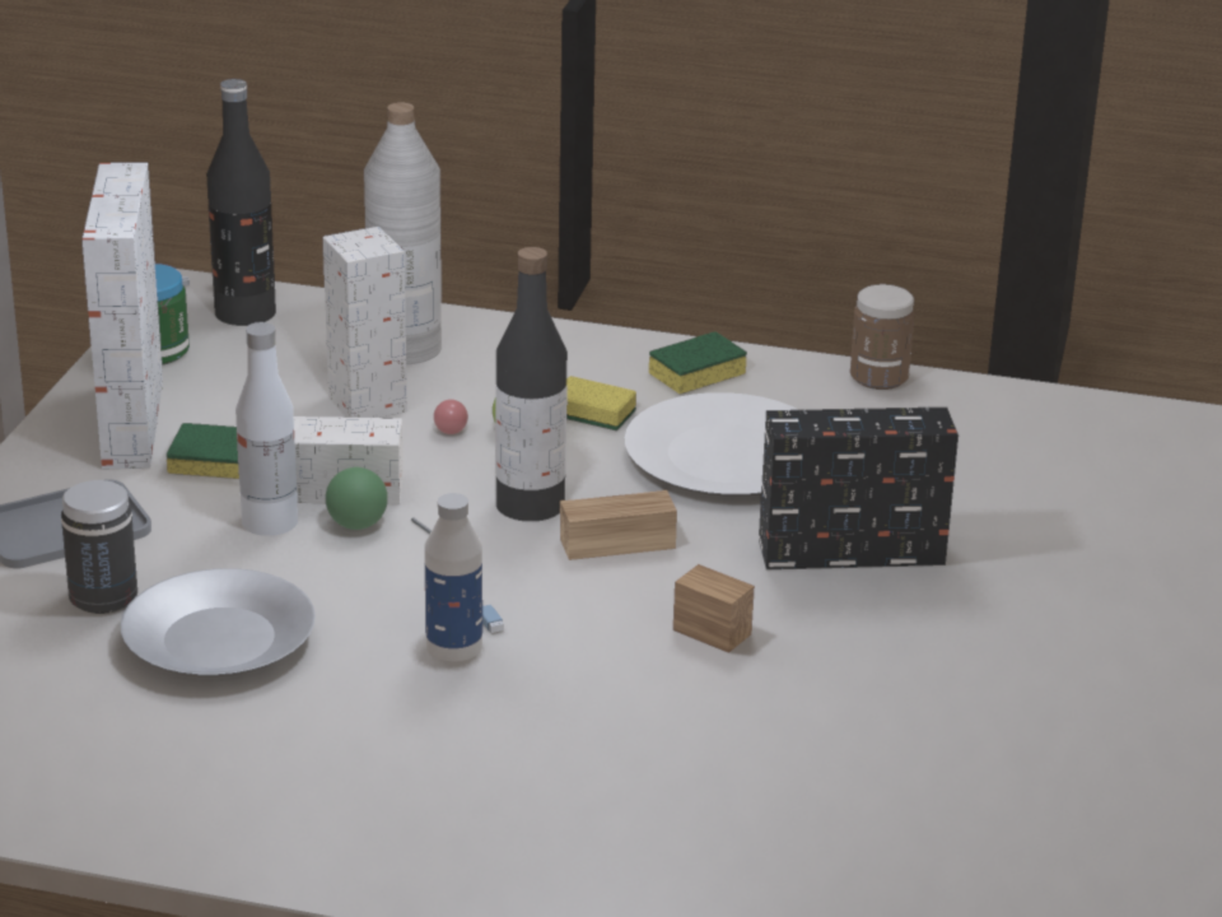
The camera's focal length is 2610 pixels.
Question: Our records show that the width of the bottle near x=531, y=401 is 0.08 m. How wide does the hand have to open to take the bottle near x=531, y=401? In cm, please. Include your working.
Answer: Actual size = 8.0 cm (as stated)
There's nothing to calculate: the width is 8.0 cm.
